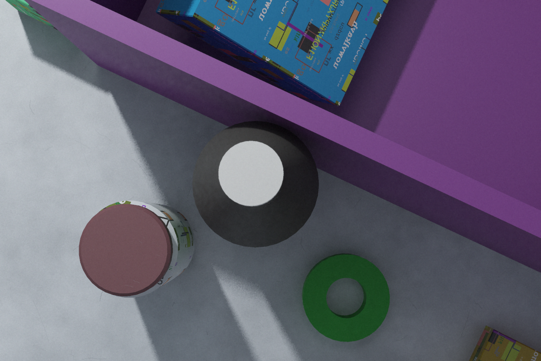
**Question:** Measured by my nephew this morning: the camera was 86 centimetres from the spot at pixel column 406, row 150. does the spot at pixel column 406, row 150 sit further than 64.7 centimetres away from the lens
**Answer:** Yep

